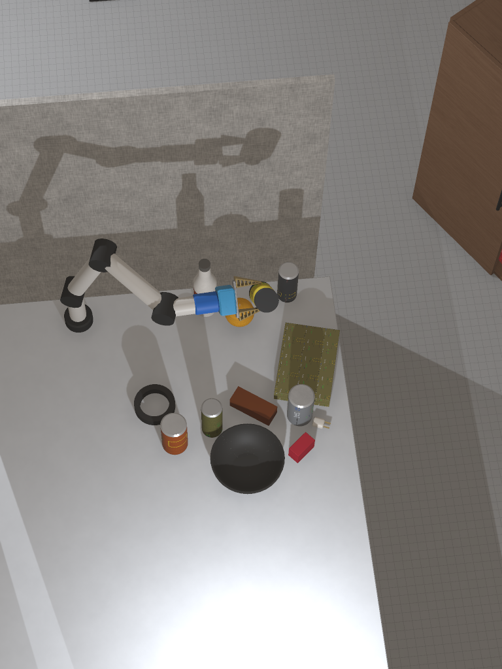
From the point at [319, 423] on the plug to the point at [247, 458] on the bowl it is 0.7 feet.
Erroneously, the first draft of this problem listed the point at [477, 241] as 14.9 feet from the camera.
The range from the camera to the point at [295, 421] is 12.3 feet.
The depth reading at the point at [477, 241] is 15.3 feet.
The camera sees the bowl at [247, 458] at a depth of 12.3 feet.
